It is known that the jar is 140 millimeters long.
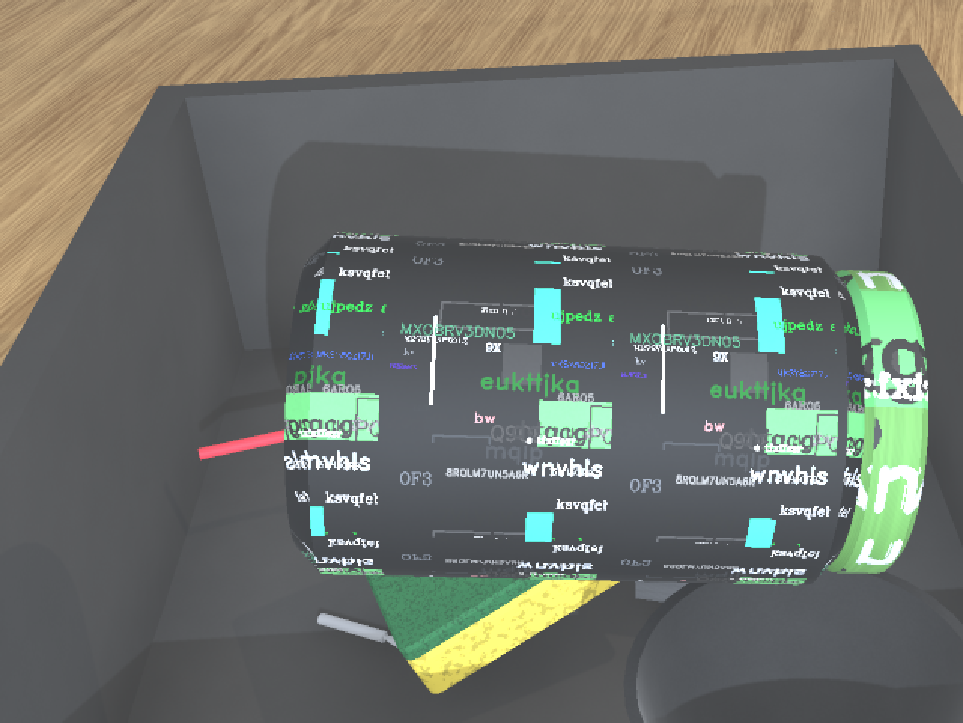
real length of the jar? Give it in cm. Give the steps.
True size ≈ 14.0 cm (given)
There's nothing to calculate: the length is 14.0 cm.
